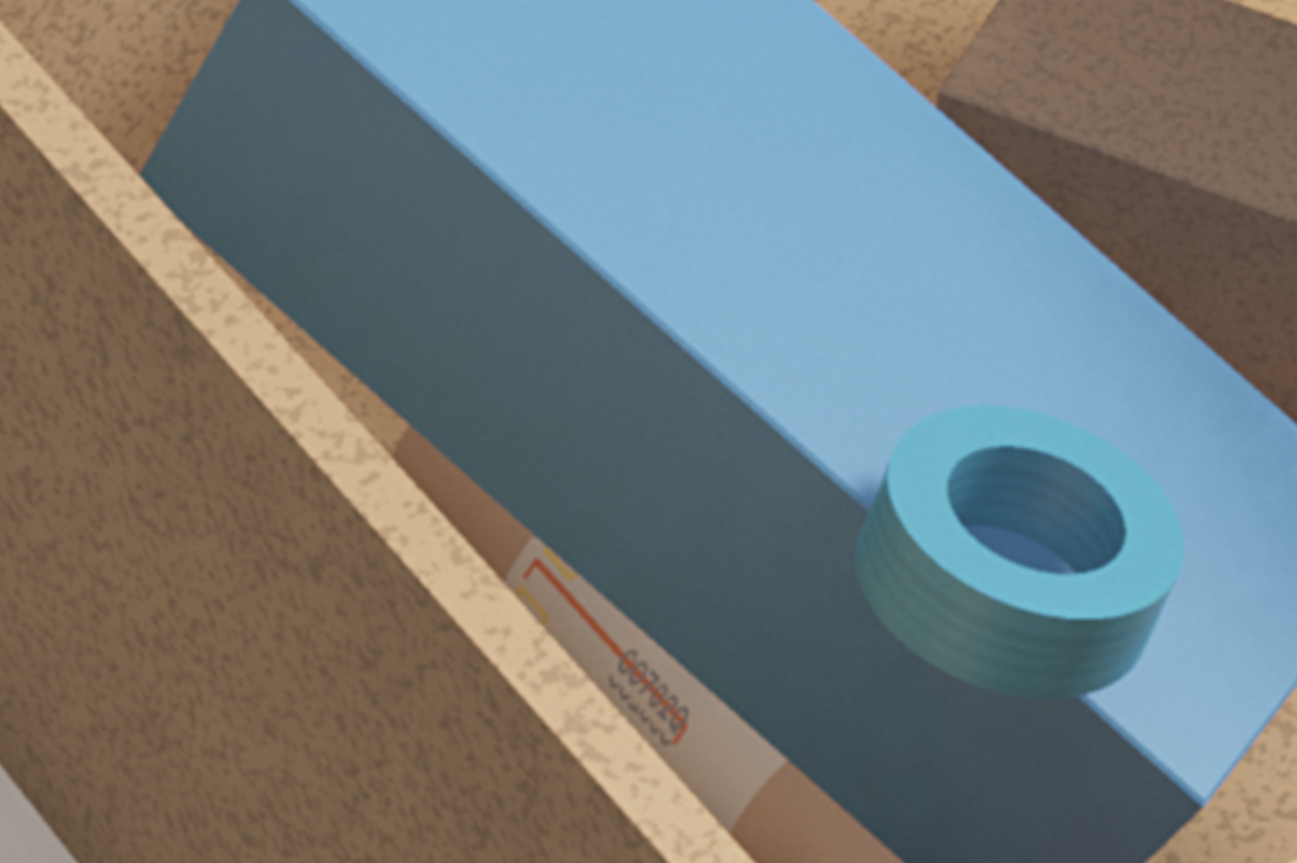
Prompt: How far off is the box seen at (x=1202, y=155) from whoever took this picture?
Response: ~0.953 meters

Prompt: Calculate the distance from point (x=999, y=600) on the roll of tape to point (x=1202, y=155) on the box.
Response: ~0.21 meters

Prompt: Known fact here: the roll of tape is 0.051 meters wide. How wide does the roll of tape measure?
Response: 0.051 meters

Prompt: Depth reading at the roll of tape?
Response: ~0.766 meters

